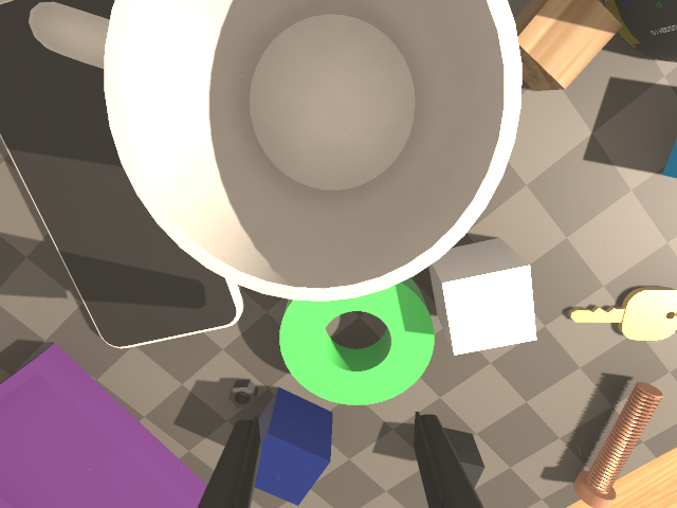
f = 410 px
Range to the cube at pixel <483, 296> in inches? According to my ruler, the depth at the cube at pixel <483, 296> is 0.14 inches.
It looks closer to 6.5 inches, so I'd double-check that 0.14 inches.
